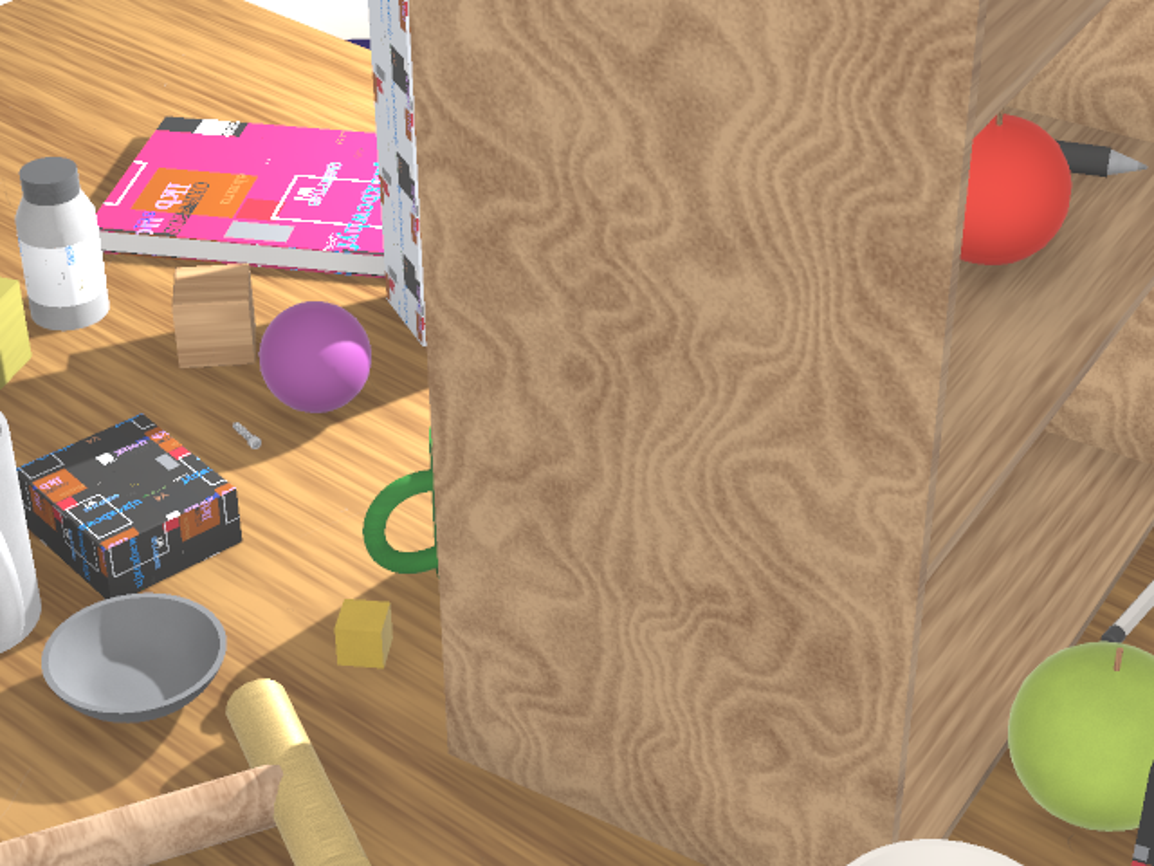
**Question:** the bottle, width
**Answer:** approximately 4.1 cm

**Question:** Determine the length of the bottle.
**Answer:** approximately 9.4 cm

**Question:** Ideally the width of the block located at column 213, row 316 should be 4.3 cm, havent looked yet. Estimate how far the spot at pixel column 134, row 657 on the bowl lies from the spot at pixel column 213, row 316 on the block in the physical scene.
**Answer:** approximately 23.9 cm

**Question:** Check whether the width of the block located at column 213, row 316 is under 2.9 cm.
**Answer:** no

